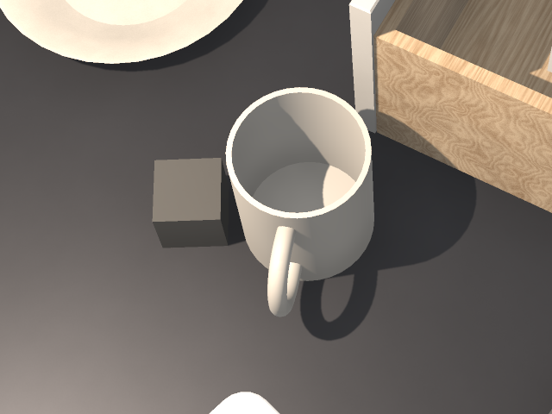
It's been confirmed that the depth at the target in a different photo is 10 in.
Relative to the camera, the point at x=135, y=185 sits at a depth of 32 in.
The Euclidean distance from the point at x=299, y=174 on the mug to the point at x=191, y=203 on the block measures 2.9 in.
